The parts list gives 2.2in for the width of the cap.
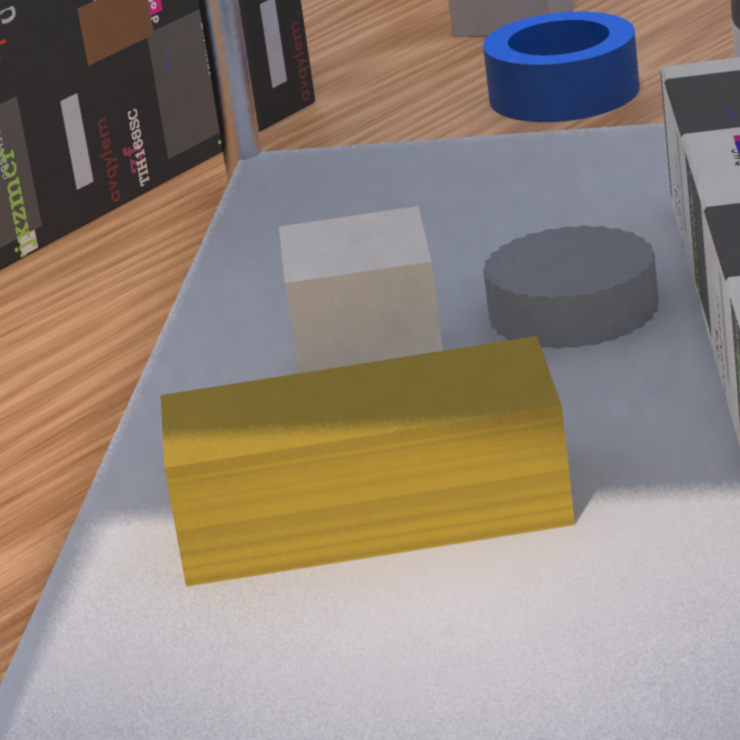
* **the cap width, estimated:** 2.2in.
